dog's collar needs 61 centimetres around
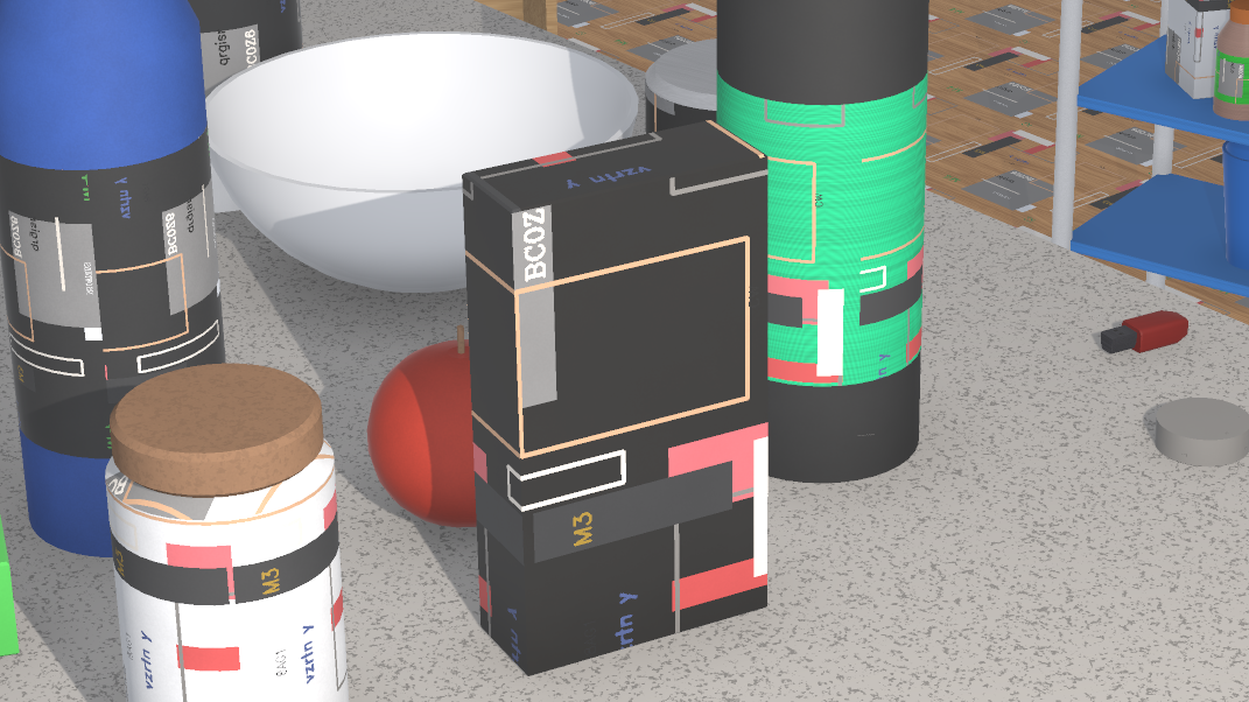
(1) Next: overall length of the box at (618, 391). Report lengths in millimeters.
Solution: 173 mm.
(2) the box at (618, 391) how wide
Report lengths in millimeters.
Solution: 99 mm.
